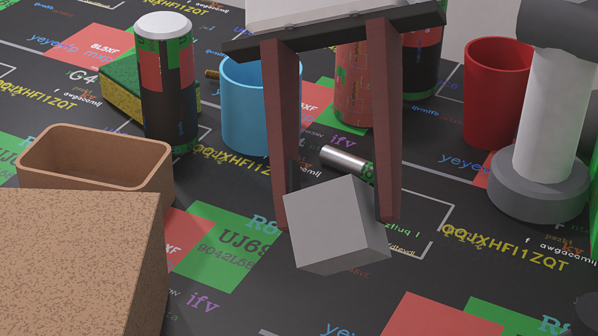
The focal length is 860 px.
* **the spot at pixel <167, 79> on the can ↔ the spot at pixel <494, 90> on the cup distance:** 31 cm
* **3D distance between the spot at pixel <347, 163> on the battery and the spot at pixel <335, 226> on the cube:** 43 cm
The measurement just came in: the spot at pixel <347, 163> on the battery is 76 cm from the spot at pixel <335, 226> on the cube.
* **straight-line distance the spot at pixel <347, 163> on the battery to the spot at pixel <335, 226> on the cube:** 76 cm
